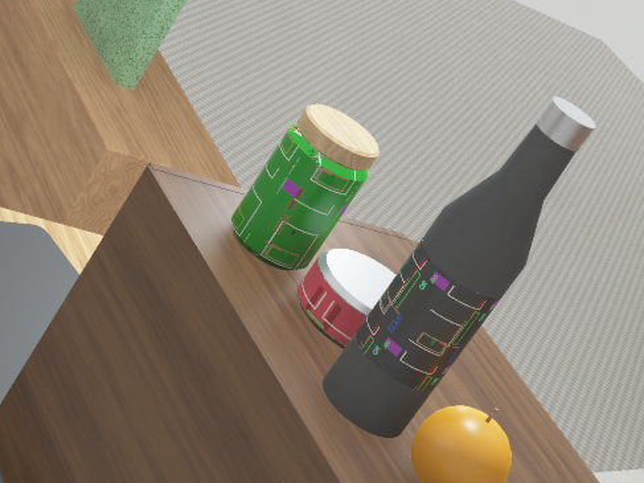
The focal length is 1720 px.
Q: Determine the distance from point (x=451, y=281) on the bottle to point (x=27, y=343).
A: approximately 53.1 cm
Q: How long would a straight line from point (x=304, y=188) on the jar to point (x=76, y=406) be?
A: approximately 22.9 cm
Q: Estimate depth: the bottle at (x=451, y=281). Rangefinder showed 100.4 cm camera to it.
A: 100.4 cm
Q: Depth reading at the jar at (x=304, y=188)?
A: approximately 113.5 cm
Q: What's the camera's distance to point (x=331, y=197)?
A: approximately 114 cm
